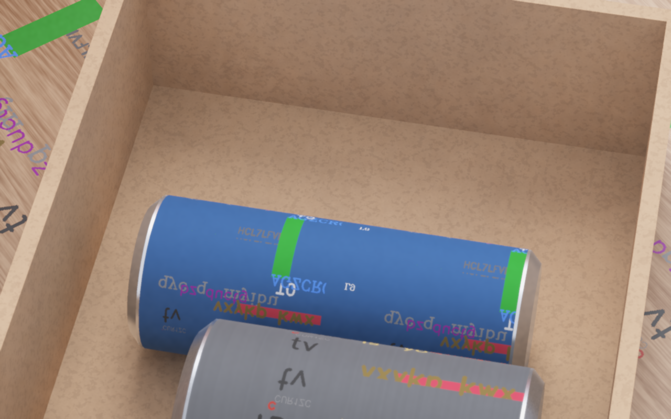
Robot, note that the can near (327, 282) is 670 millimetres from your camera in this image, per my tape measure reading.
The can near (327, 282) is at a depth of 670 millimetres.
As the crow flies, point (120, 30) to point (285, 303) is 106 millimetres.
